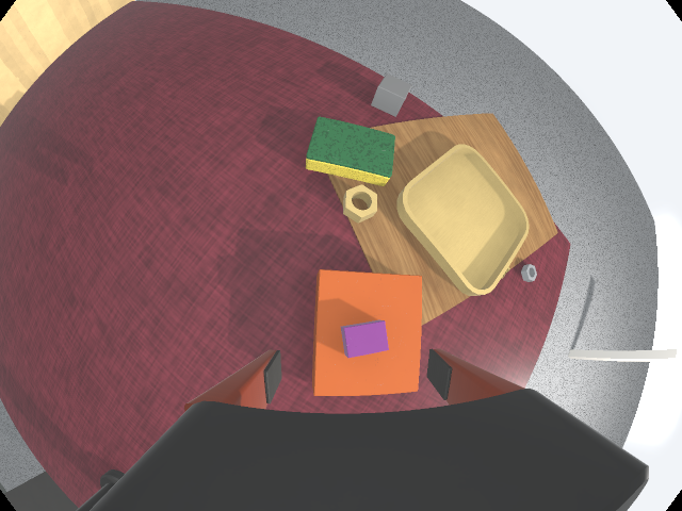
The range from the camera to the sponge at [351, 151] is 30.2 centimetres.
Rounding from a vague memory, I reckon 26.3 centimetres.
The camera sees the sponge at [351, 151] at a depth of 30.2 centimetres.
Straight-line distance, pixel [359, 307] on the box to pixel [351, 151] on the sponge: 18.7 centimetres.
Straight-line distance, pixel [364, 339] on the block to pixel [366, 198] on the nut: 17.3 centimetres.
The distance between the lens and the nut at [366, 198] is 31.7 centimetres.
